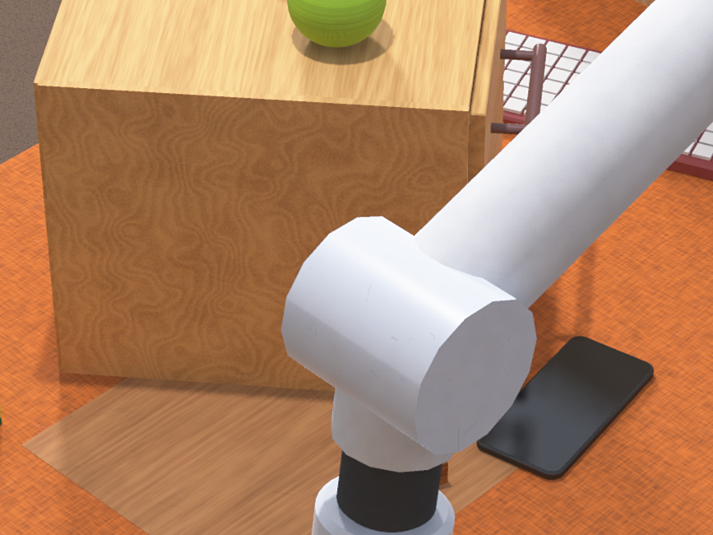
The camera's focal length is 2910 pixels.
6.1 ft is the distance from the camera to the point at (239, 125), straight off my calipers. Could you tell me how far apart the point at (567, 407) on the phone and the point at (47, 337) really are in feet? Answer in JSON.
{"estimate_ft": 1.2}
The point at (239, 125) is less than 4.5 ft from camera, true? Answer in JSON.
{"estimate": false}
